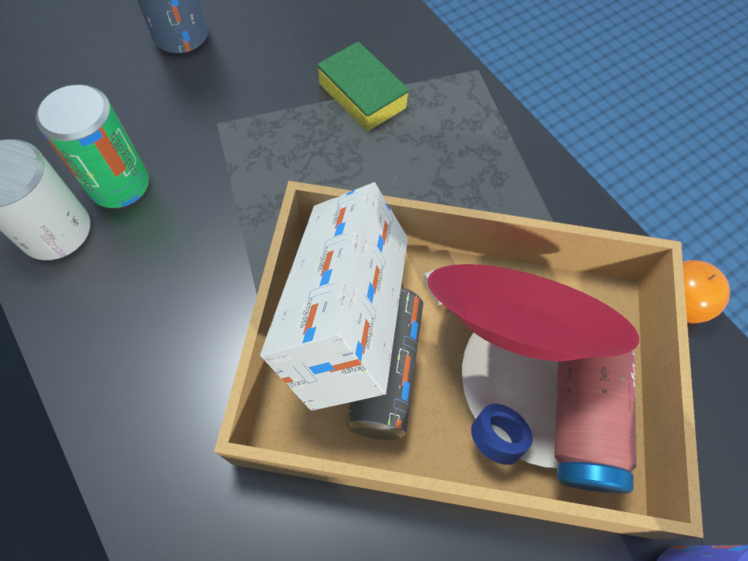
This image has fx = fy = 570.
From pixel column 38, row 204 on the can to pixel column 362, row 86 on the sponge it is 36 centimeters.
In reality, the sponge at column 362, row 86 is 7 centimeters wide.
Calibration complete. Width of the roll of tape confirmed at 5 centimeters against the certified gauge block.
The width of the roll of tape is 5 centimeters.
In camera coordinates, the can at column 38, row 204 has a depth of 55 centimeters.
